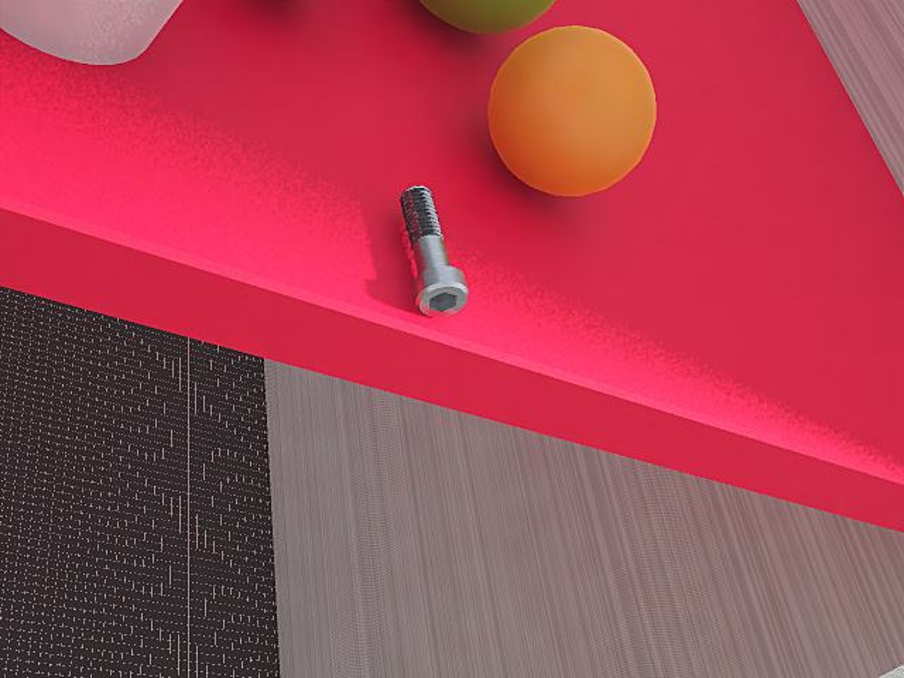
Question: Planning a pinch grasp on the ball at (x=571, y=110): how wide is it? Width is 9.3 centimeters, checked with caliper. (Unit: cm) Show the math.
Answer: Real size = 9.3 cm (your figure)
Answer: 9.3 cm
